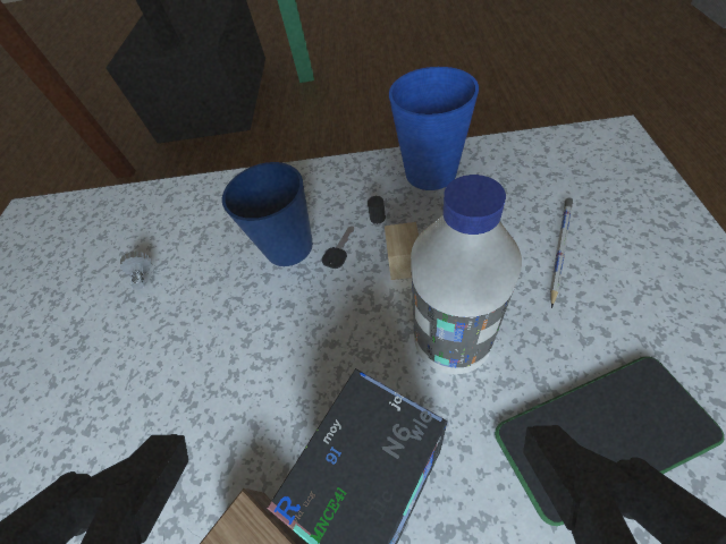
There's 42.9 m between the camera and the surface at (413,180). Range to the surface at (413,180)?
About 42.9 cm, going by the photo. Is 42.9 m a typo?
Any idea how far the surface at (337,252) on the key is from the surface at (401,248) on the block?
roughly 8.1 cm
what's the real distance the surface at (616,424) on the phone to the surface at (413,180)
It's about 29.4 cm.
